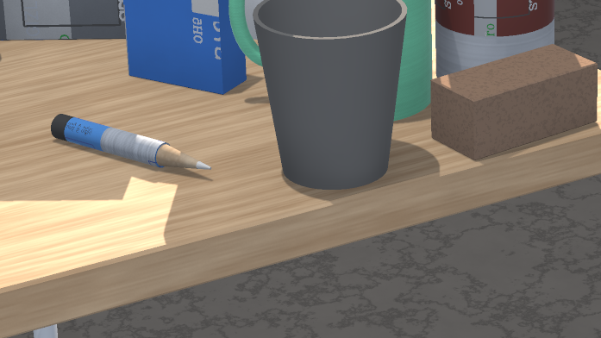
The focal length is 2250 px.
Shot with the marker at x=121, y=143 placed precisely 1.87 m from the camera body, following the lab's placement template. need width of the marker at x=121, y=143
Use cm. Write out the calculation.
Distance ≈ 187.0 cm (your figure)
Endpoints: (127, 158), (134, 133)
Size in the image = sqrt((134 - 127)^2 + (158 - 133)^2) = 26 px
Physical size = distance * size in the image / focal length = 187.0 * 26 / 2250 = 2.2 cm
